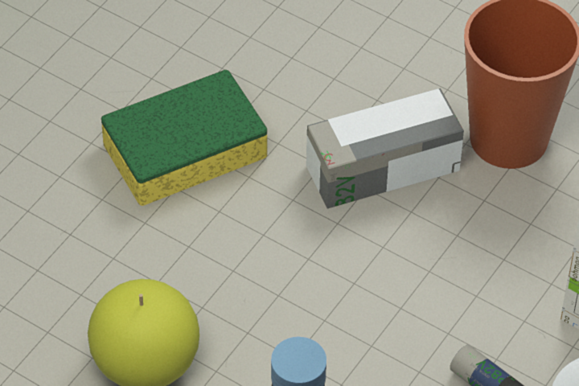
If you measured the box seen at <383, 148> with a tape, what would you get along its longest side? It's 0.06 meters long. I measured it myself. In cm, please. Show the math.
Physical span ≈ 6.0 cm (from the question)
No estimate is needed, so the answer is 6.0 cm.
